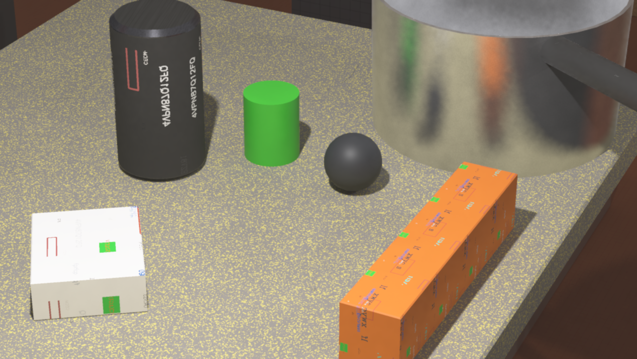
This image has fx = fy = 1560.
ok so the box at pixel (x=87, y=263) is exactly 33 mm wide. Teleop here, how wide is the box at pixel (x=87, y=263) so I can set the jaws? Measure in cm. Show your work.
True span = 3.3 cm (your figure)
So the width is 3.3 cm.
